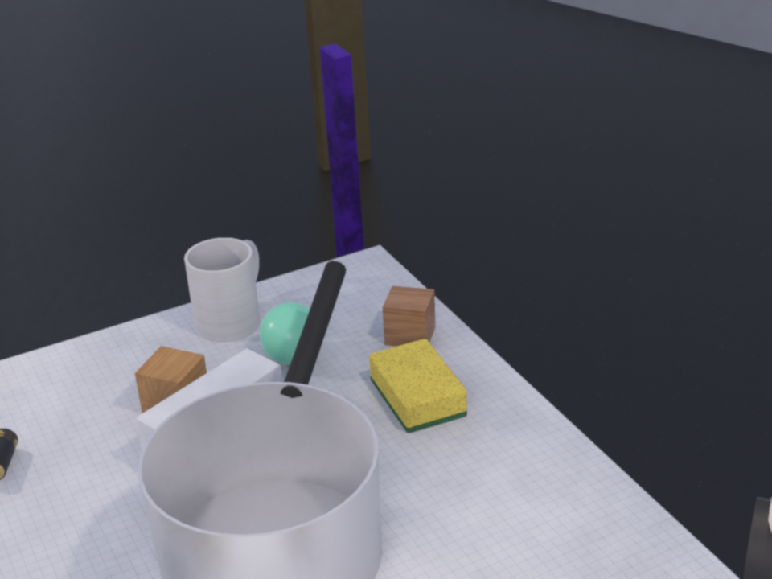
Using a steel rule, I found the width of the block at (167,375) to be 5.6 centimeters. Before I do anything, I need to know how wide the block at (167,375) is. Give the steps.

True span = 5.6 cm (from the question)
So the width is 5.6 cm.
